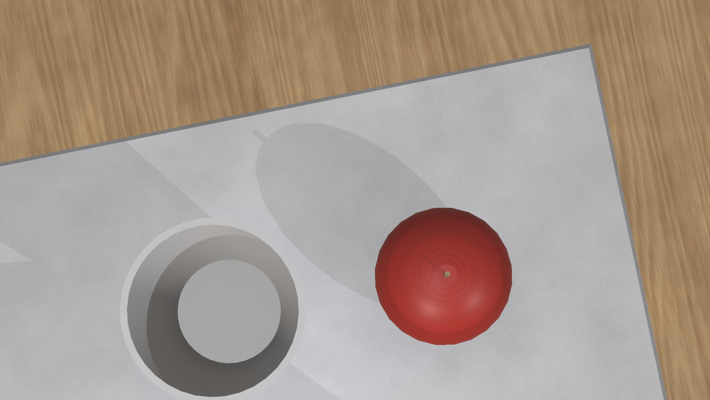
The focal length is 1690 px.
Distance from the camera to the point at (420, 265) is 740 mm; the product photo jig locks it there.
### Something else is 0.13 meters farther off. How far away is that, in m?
It works out to 0.87 meters.

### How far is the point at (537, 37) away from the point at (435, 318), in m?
Straight line: 0.928 meters.

